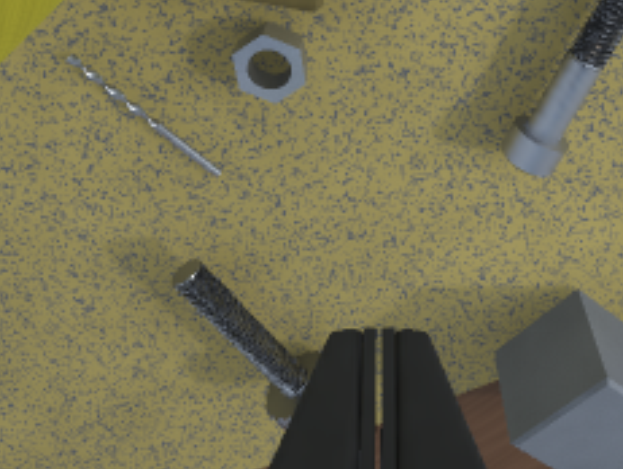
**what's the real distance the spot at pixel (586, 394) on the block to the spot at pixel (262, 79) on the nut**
roughly 14.4 cm

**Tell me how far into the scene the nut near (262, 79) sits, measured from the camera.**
roughly 21.6 cm

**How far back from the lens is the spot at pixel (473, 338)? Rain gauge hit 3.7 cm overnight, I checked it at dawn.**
roughly 28.5 cm

